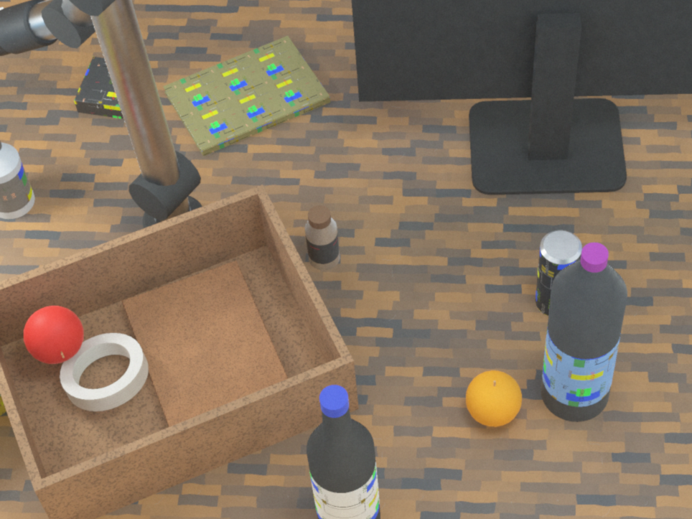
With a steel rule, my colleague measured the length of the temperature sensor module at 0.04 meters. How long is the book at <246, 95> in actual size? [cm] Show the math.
Depth ≈ 215.5 cm
Edges: (182, 121), (309, 67)
Size in pixels = sqrt((309 - 182)^2 + (121 - 67)^2) = 138 px
Focal length ≈ 1460 px
True size = depth * size in pixels / focal length = 215.5 * 138 / 1460 = 20.4 cm
